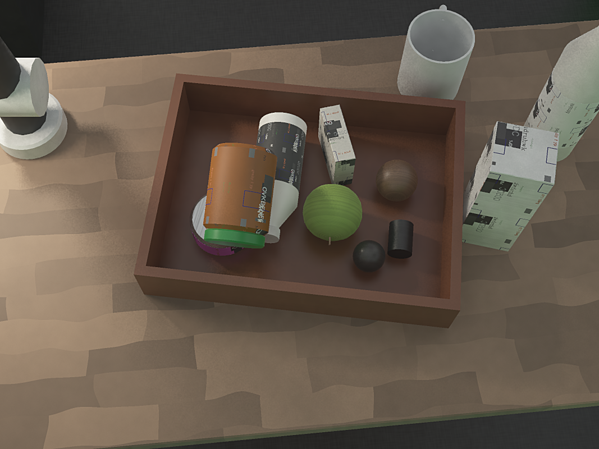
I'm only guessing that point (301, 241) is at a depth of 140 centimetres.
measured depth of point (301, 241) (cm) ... 104
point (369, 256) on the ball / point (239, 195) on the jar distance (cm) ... 19
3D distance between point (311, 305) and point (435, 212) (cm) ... 23
